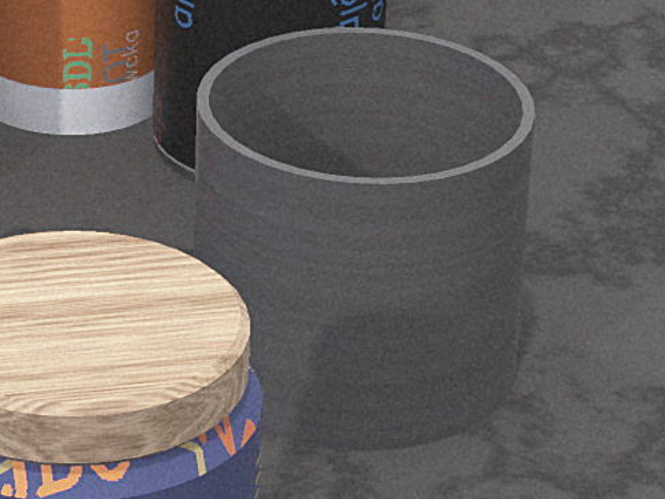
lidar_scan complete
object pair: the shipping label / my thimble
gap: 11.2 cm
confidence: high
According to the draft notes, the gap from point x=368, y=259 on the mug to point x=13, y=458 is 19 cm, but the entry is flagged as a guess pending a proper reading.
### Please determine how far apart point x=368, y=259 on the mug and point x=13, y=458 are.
Around 19.4 cm, point to point.

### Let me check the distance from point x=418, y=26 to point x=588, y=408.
About 22.5 cm.

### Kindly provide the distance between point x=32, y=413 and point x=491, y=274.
Somewhere around 22.7 cm.

